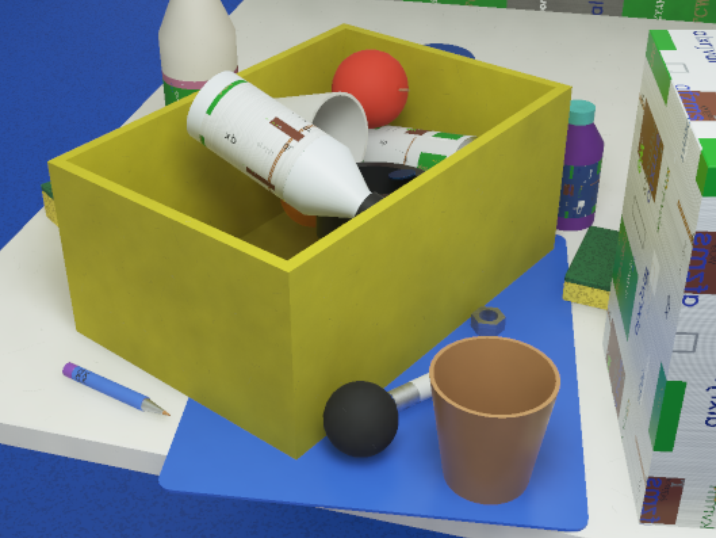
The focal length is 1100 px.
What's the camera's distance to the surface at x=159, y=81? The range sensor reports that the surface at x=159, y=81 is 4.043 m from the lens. 4.043 m.
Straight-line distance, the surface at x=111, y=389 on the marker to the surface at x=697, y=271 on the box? 0.532 m.
